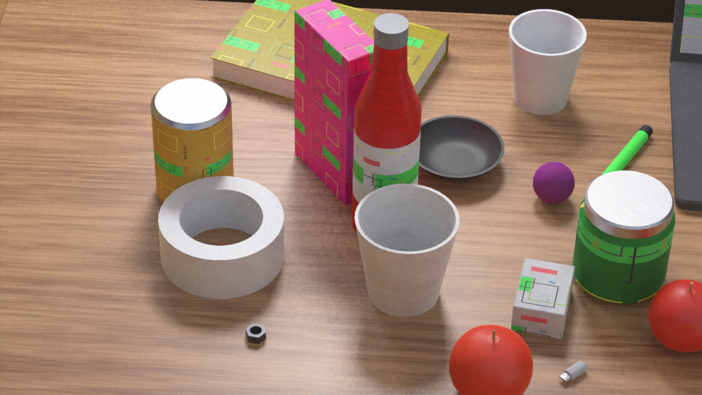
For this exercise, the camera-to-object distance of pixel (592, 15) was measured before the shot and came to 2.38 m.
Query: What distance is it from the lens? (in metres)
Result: 2.38 m
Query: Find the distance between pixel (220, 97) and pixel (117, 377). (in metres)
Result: 0.29 m
